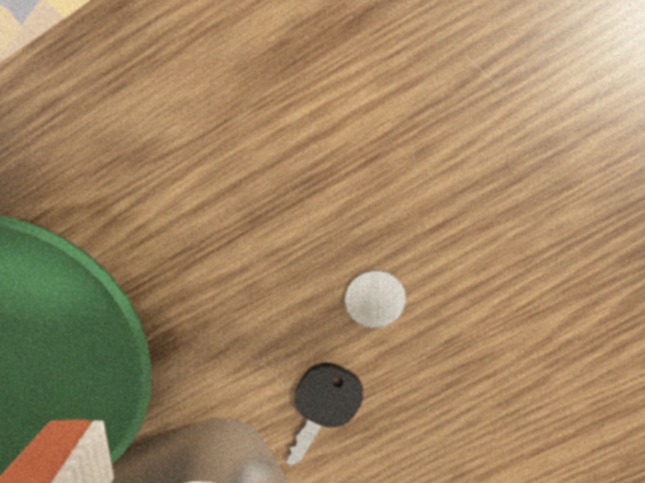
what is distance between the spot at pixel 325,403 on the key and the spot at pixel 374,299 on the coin 43 mm
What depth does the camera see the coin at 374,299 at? 193 mm
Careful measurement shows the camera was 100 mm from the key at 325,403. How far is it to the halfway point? 50 mm
